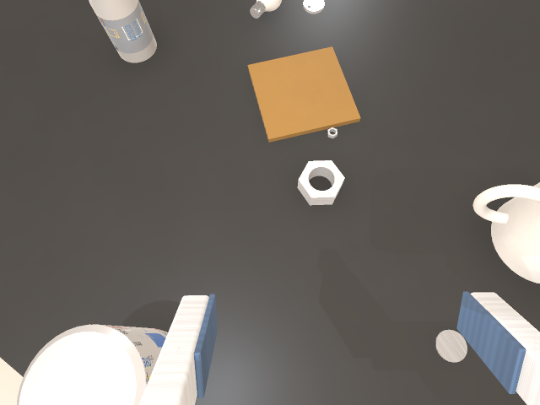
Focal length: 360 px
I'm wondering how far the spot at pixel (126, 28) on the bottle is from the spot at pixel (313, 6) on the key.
Around 22.2 cm

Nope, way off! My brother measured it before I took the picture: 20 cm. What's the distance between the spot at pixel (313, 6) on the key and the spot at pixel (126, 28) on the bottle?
20 cm

